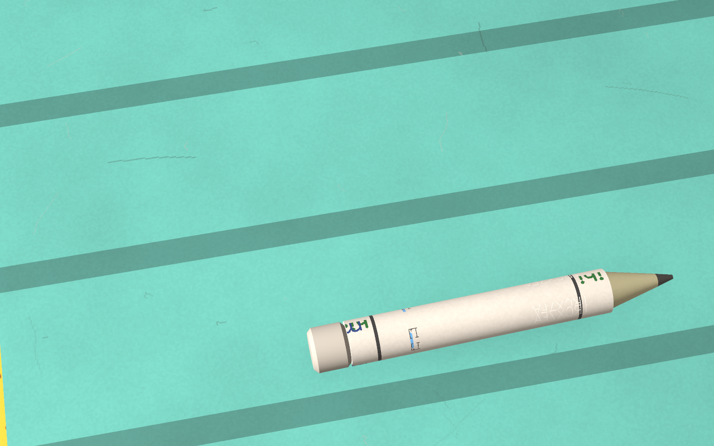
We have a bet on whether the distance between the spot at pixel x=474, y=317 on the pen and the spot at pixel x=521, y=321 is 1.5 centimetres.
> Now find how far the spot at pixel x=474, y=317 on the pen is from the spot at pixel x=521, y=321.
1.2 centimetres
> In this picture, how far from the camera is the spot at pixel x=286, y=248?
31 centimetres
